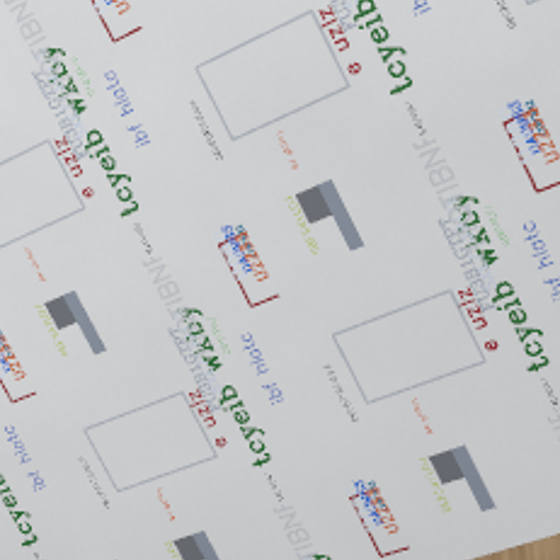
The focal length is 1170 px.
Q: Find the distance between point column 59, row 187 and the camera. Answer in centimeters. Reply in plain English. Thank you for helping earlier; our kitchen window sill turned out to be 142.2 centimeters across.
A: Point column 59, row 187 is at a depth of 23.3 centimeters.
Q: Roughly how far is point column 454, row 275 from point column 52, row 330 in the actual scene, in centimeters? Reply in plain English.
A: Straight-line distance, point column 454, row 275 to point column 52, row 330: 8.4 centimeters.
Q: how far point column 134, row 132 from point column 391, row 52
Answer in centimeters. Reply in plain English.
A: The straight-line distance between point column 134, row 132 and point column 391, row 52 is 5.2 centimeters.
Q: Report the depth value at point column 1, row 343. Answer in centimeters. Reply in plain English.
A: The distance from the camera to point column 1, row 343 is 24.8 centimeters.
